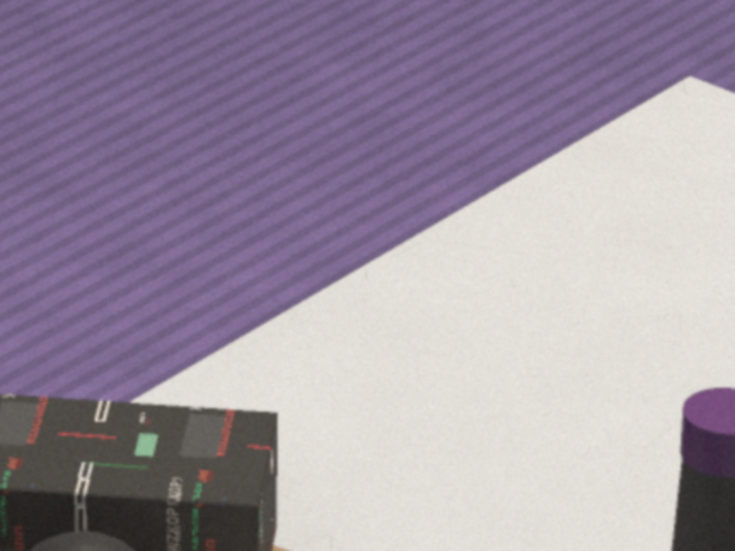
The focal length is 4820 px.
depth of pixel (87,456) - 7 ft
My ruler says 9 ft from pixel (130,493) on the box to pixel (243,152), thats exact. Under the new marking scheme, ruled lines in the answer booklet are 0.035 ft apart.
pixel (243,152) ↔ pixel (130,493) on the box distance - 9 ft
